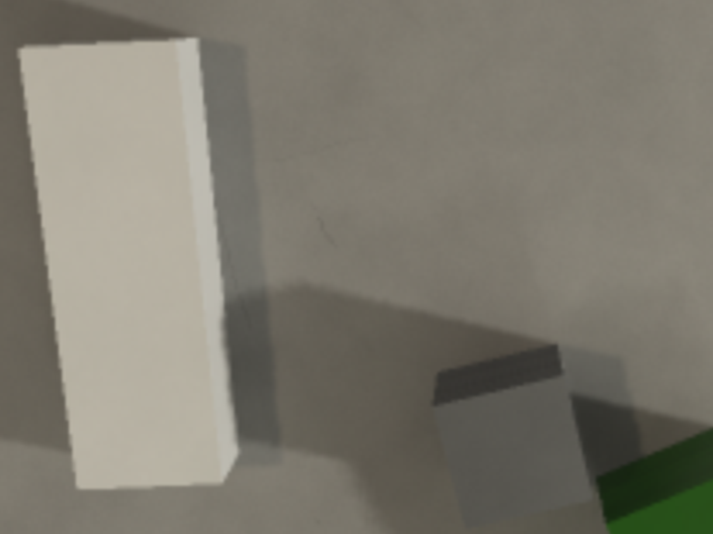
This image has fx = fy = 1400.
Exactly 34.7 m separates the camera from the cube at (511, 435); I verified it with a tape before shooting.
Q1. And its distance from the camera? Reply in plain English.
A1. About 34.7 centimetres, going by the photo. Is 34.7 m a typo?

